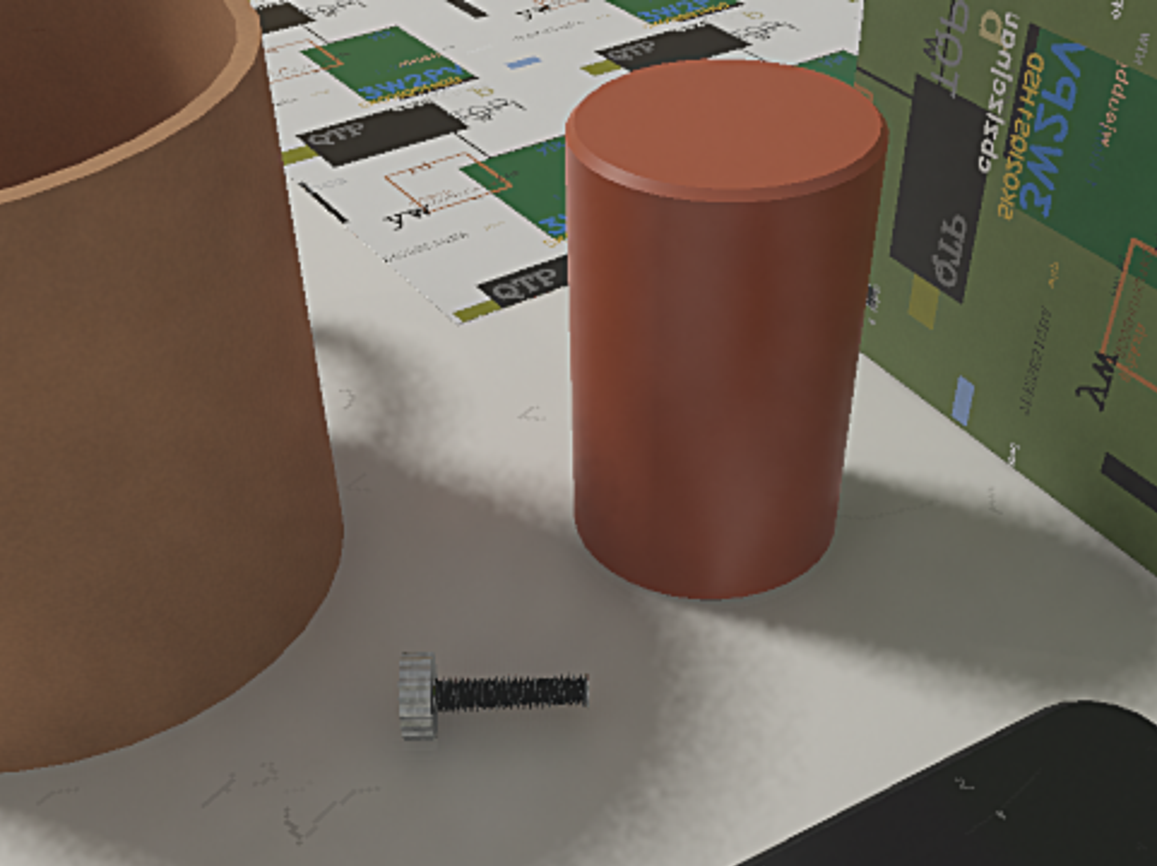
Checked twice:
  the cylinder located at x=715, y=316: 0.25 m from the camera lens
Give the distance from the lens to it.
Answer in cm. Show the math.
Distance: about 25.0 cm (your figure)
Answer: 25.0 cm
